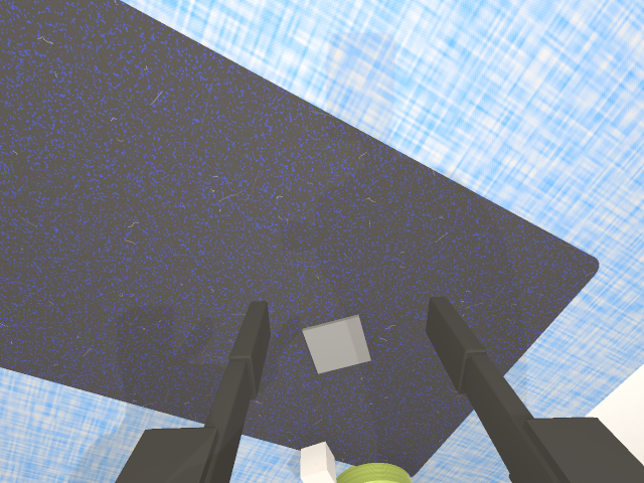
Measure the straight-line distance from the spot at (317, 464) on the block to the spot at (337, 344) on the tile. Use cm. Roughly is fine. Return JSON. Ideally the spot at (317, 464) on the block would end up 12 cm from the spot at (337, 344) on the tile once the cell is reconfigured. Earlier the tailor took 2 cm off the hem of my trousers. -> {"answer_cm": 13}
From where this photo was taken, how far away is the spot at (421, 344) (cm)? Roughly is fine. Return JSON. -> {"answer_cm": 26}
